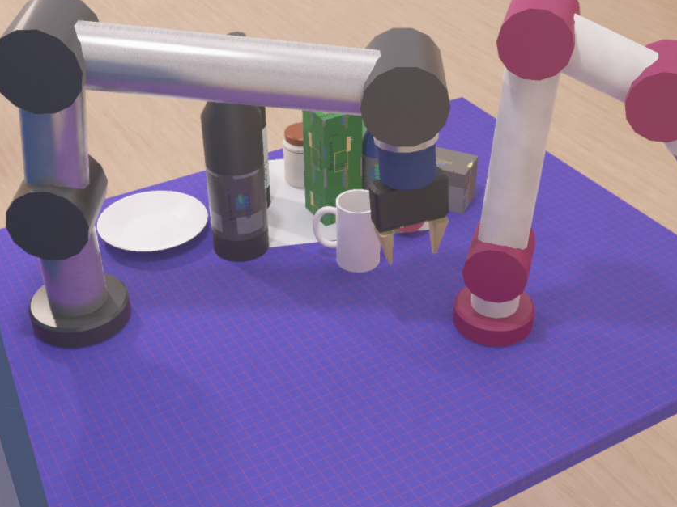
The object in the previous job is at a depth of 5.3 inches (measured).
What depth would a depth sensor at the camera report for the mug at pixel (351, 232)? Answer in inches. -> about 56.4 inches
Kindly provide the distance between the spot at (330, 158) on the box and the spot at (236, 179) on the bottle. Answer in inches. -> about 6.8 inches
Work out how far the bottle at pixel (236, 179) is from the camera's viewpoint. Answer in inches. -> about 55.6 inches
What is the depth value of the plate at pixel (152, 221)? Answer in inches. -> about 62.5 inches
